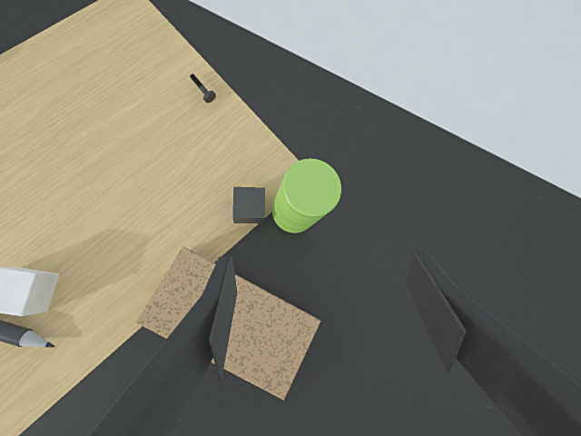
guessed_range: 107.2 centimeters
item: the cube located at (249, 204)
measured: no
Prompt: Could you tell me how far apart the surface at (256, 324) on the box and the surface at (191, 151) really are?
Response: About 15.8 centimeters.

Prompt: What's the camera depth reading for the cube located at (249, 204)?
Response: About 24.5 centimeters.

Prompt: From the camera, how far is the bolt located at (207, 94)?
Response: About 27.2 centimeters.

